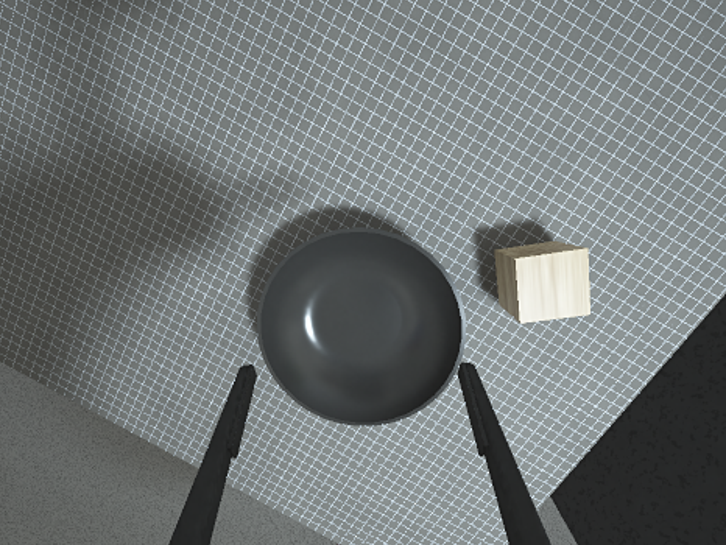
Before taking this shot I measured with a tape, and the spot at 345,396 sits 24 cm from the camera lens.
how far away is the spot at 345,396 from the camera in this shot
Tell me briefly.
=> 24 cm.
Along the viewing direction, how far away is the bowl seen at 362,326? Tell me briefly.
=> The depth is 24.3 cm.
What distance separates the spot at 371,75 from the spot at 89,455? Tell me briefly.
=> 142.5 cm
